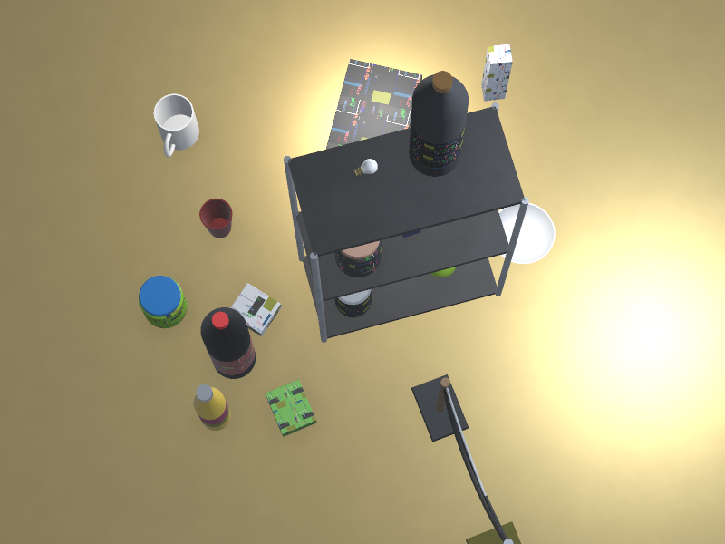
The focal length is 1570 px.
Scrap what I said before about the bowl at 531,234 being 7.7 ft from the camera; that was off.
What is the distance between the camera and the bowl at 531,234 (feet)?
10.6 ft

